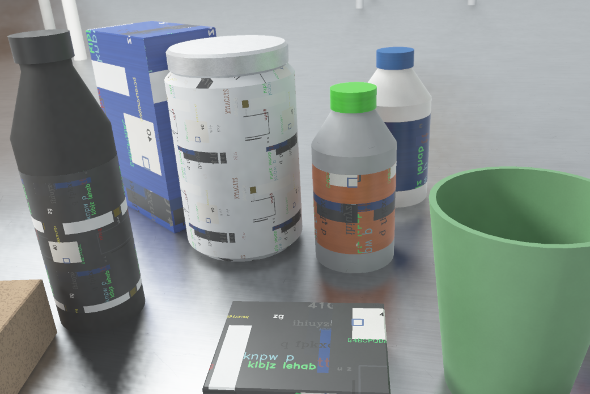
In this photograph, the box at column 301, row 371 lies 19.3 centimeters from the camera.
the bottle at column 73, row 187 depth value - 22.6 centimeters
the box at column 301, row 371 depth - 19.3 centimeters
